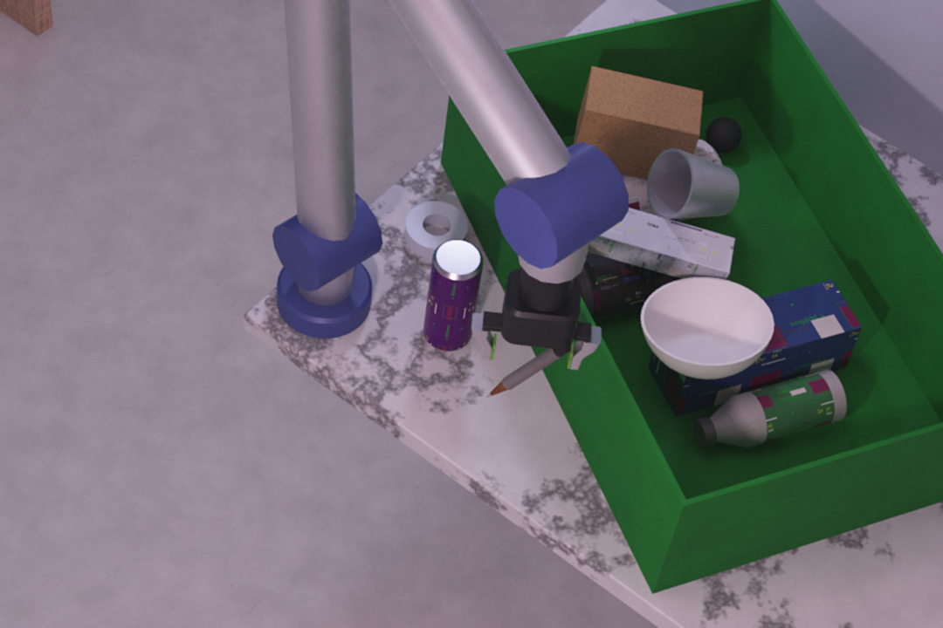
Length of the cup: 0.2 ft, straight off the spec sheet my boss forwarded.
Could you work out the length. It's 0.2 ft long.
